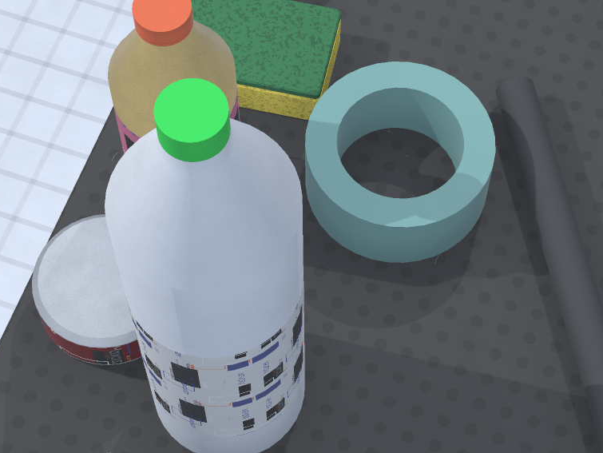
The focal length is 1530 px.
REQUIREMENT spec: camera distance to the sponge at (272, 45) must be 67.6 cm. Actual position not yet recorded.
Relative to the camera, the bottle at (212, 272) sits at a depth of 65.7 cm.
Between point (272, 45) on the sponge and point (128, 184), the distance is 31.7 cm.
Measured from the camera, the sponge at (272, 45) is 95.6 cm away.
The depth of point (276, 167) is 66.7 cm.
